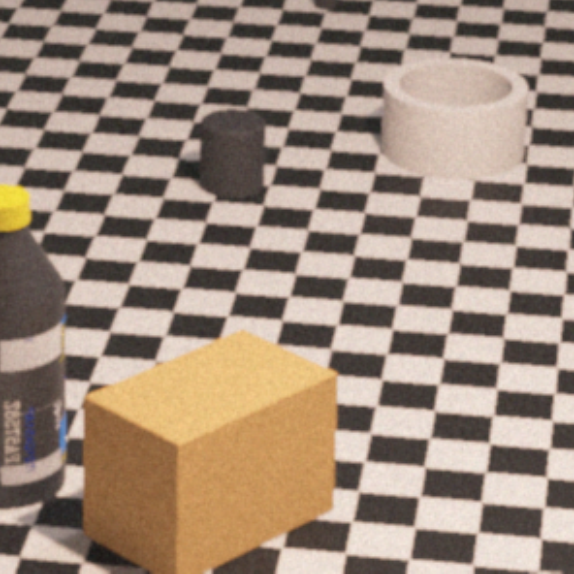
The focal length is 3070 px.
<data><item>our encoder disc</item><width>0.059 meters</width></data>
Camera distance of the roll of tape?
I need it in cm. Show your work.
Physical size ~ 9.3 cm
Endpoints: (382, 118), (524, 118)
Size in the image = 524 - 382 = 142 px
Depth = focal length * physical size / size in the image = 3070 * 9.3 / 142 = 201.1 cm
